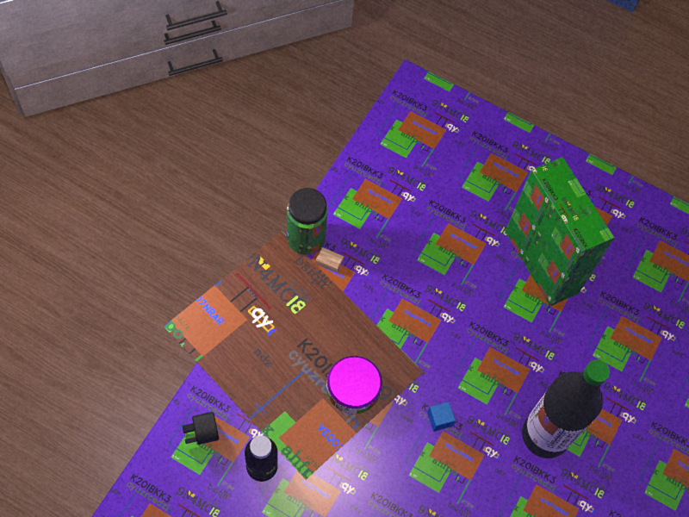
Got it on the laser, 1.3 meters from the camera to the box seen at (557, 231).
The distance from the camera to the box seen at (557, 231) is 1.3 meters.
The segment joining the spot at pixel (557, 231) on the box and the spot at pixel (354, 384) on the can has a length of 0.31 meters.
